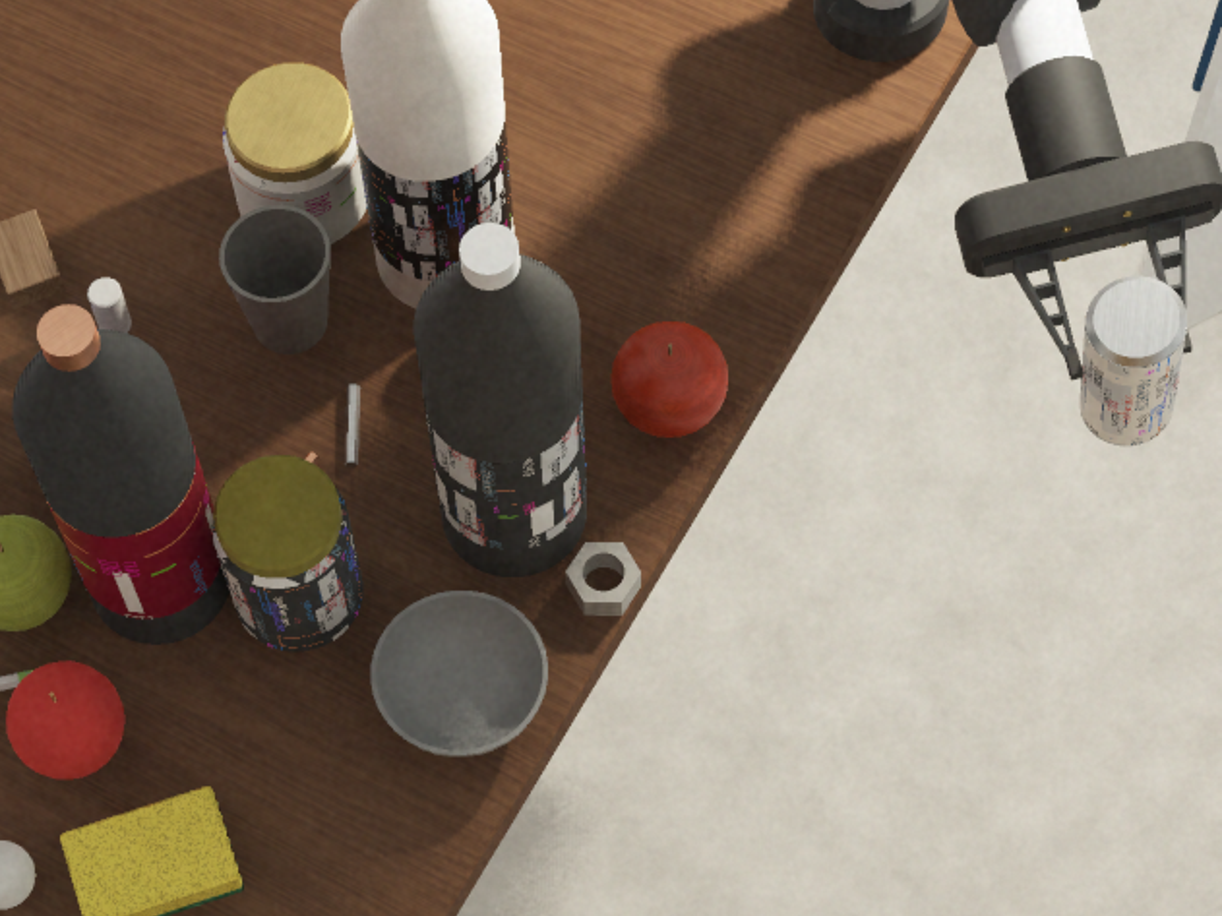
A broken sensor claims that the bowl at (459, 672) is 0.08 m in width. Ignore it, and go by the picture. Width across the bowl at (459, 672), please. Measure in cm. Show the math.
Distance ≈ 166.4 cm
Edge pixels: (370, 673), (547, 673)
Size in pixels = 547 - 370 = 177 px
Focal length ≈ 2850 px
Real size = distance * size in pixels / focal length = 166.4 * 177 / 2850 = 10.3 cm
